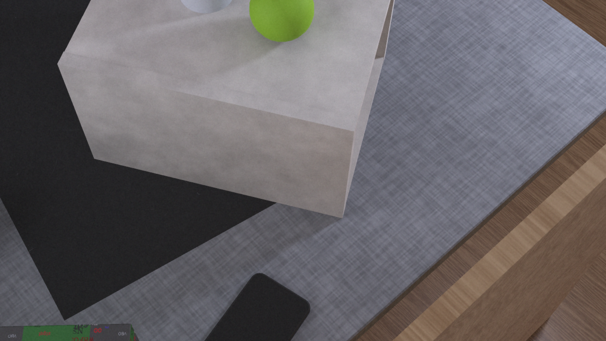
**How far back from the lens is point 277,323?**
35.3 in

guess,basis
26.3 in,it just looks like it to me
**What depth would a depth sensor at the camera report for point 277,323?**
35.3 in

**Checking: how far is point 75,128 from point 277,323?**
14.2 in

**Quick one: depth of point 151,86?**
32.8 in

